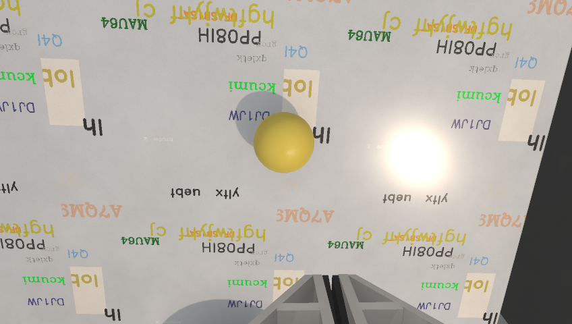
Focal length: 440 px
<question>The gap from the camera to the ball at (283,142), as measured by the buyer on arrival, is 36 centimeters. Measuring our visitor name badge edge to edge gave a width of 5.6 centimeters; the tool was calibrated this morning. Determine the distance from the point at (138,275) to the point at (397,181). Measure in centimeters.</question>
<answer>28.3 cm.</answer>
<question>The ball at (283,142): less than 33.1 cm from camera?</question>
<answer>No.</answer>
